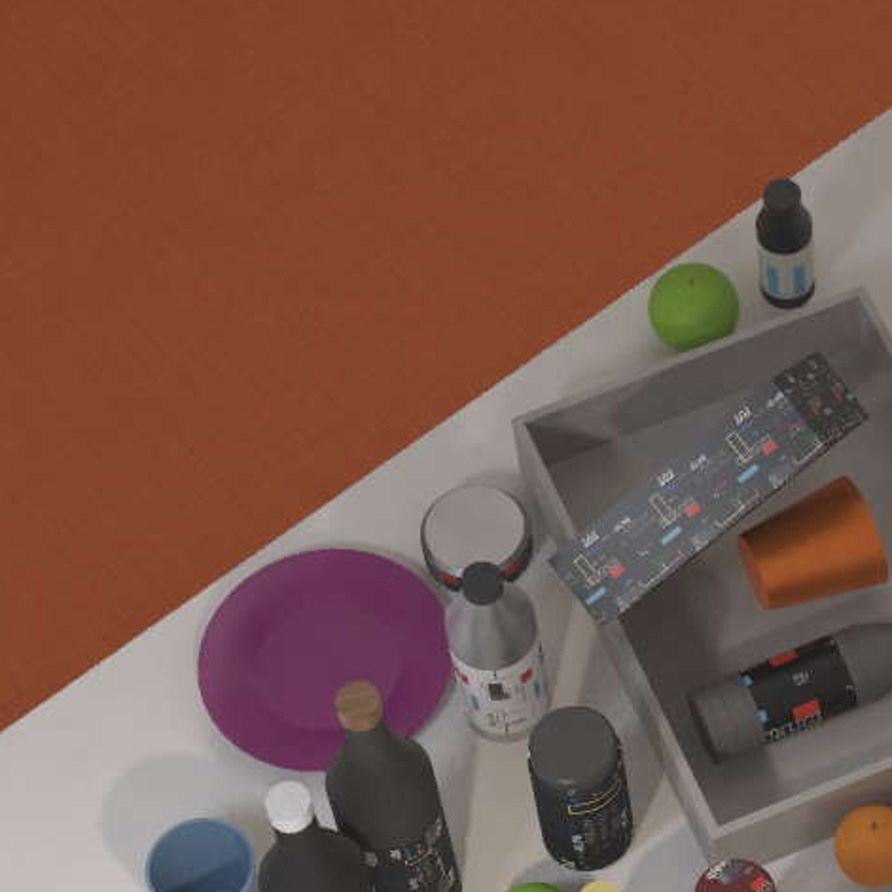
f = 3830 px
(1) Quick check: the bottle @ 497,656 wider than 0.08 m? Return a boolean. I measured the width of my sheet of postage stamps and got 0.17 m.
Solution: False
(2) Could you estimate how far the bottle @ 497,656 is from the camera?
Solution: 2.8 m
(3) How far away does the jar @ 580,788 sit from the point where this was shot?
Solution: 2.74 m
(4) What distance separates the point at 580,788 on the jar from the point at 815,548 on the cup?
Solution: 0.29 m
